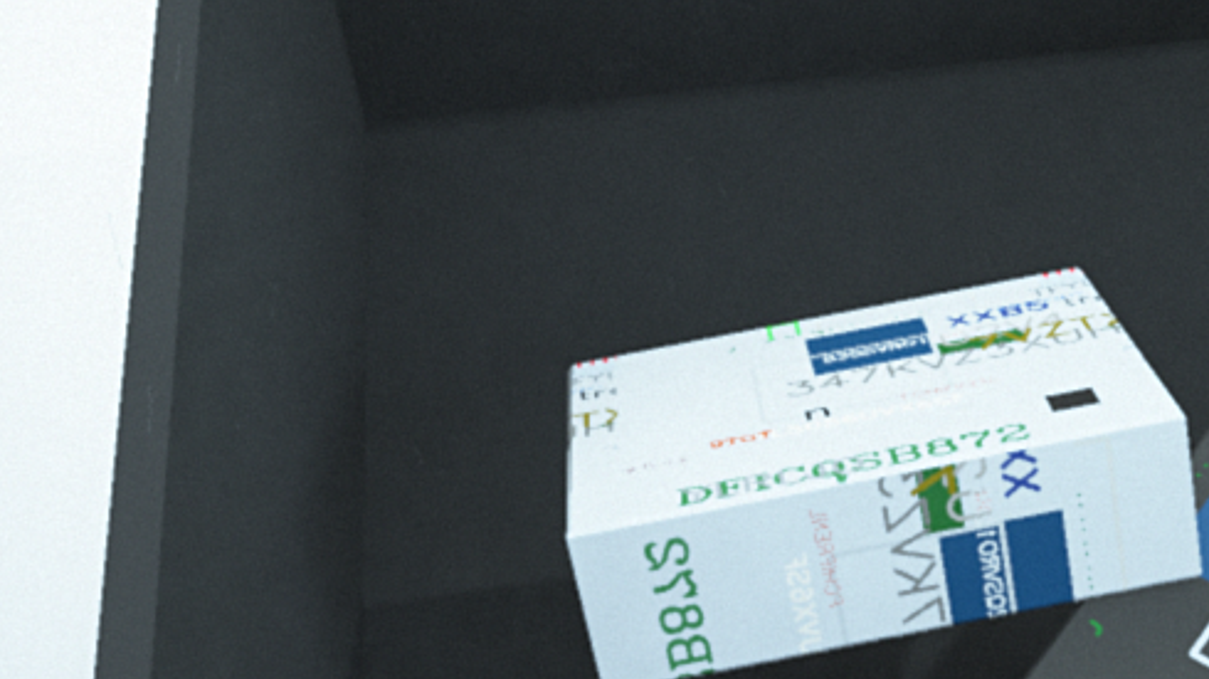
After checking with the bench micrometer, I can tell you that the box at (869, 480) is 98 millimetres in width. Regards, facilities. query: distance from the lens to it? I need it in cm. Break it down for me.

True size ≈ 9.8 cm (your figure)
Opposite edges: (569, 533), (1181, 412)
Size in pixels = √((1181 − 569)² + (533 − 412)²) = 624 px
Focal length ≈ 2180 px
Distance from the camera = focal length × true size ÷ size in pixels = 2180 × 9.8 ÷ 624 = 34.2 cm
